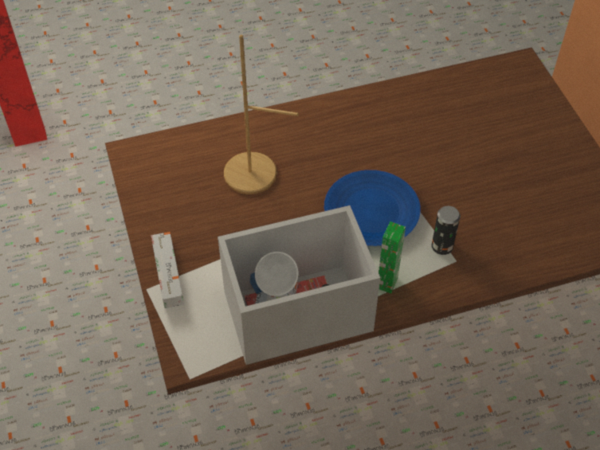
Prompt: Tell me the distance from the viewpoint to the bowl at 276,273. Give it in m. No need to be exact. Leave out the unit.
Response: 2

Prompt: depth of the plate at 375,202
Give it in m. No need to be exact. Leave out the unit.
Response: 2.3

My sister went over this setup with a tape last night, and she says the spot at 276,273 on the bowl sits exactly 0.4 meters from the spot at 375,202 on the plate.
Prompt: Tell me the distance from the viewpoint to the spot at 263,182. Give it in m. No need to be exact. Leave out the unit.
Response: 2.2

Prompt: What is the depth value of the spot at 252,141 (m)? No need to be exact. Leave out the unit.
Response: 2.3

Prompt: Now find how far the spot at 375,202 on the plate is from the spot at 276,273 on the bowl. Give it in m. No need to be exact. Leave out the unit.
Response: 0.4

